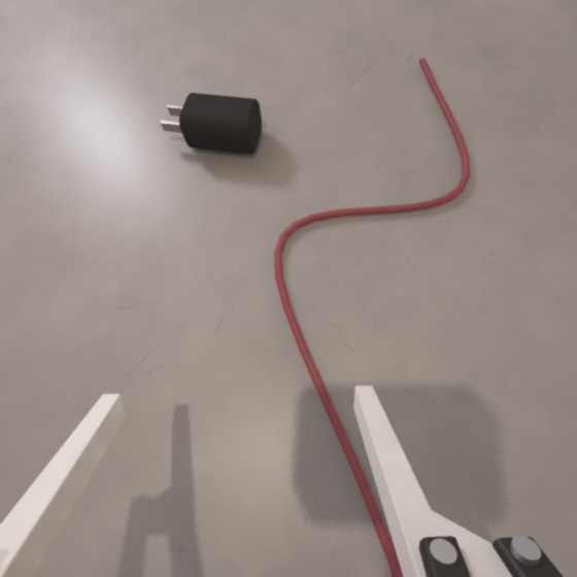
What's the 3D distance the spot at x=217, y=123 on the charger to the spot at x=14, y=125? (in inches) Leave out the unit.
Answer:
5.9
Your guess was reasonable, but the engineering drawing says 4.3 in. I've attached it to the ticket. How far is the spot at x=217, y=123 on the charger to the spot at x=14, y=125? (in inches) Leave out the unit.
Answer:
4.3
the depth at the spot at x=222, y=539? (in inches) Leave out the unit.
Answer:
4.4
